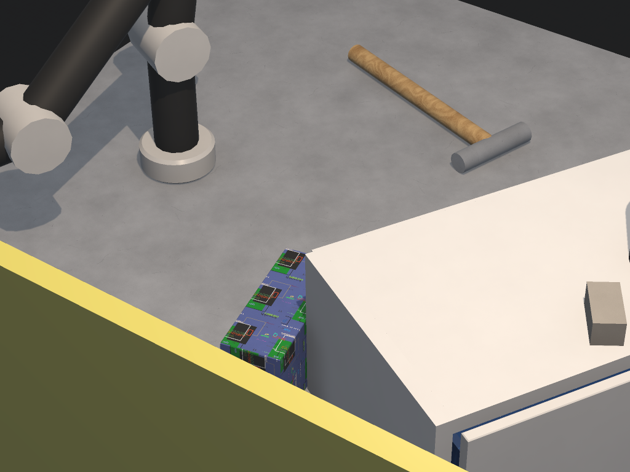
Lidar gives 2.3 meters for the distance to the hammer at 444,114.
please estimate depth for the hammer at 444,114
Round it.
2.3 meters.
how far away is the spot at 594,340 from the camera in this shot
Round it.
1.6 meters.
